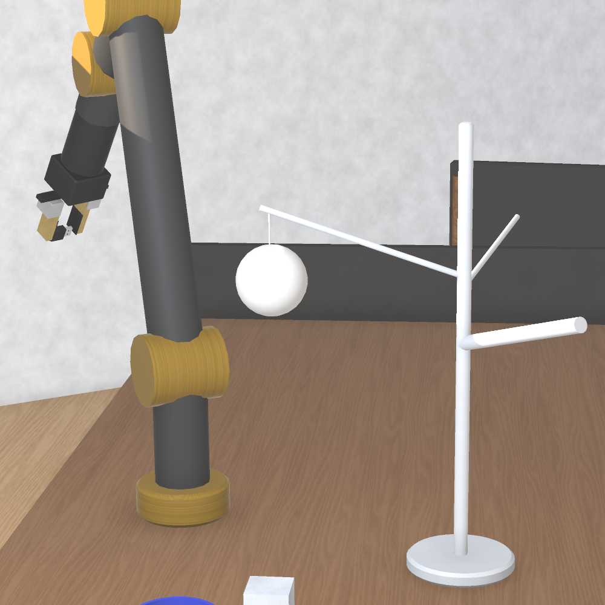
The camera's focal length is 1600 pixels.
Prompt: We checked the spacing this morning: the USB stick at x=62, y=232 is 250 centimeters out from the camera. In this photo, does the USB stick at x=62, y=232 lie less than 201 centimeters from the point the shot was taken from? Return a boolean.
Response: false

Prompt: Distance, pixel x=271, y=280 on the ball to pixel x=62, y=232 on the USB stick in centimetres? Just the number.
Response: 80

